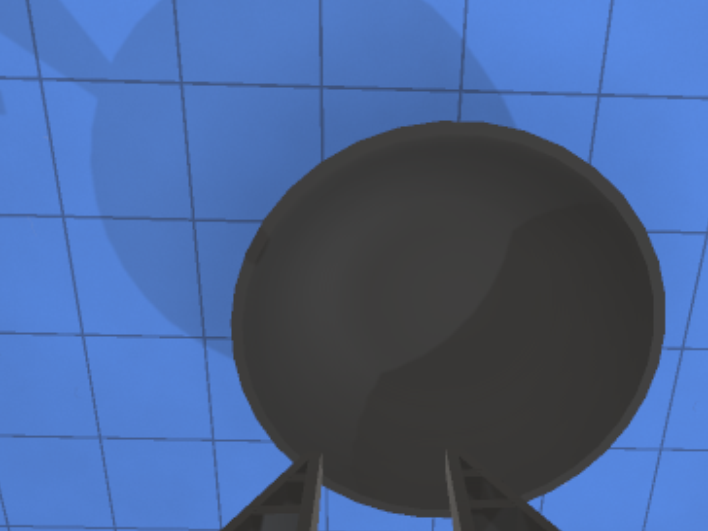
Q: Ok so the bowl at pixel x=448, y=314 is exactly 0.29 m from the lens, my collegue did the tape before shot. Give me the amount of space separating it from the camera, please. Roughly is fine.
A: 0.29 m.
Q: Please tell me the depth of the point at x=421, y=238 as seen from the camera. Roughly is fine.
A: 0.28 m from the camera.
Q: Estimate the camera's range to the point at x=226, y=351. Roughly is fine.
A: It's 0.31 m away.
